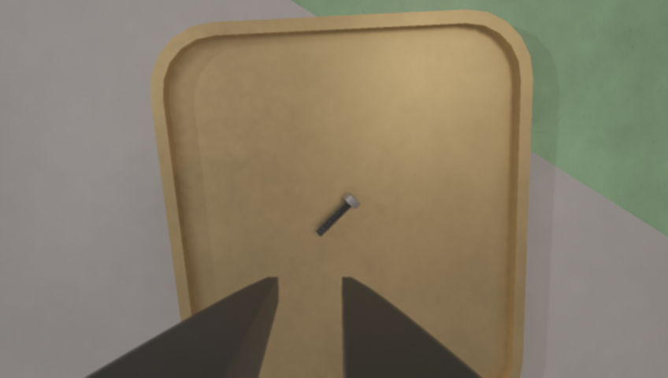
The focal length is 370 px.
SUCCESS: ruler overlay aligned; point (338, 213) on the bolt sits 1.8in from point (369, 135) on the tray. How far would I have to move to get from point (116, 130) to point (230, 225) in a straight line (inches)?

~3.1in

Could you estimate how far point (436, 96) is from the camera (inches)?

~7.9in

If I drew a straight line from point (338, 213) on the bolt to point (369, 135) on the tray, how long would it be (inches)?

1.8in

